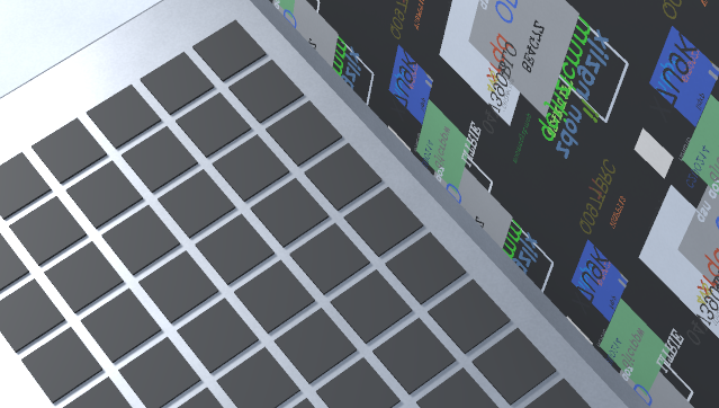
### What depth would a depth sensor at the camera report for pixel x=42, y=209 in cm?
46.9 centimeters.

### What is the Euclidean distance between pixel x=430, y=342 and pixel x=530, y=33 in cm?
9.5 centimeters.

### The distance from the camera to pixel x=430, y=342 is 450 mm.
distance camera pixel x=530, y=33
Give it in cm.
40.1 centimeters.

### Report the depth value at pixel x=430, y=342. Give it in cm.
45 centimeters.

